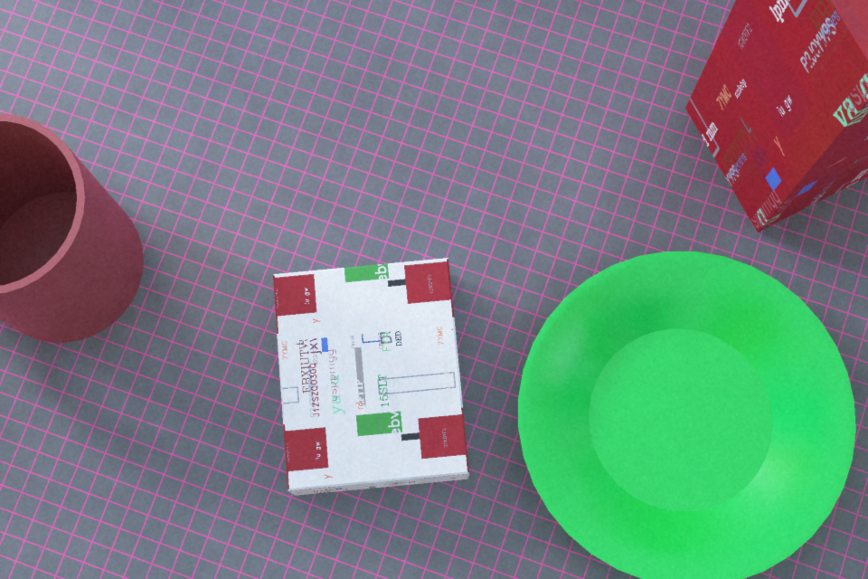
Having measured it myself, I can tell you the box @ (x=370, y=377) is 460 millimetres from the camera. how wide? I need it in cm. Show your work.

Distance ≈ 46.0 cm (as stated)
Edge pixels: (280, 385), (458, 368)
Size in pixels = √((458 - 280)² + (385 - 368)²) = 179 px
Focal length ≈ 1370 px
Actual size = distance · size in pixels / focal length = 46.0 · 179 / 1370 = 6.0 cm
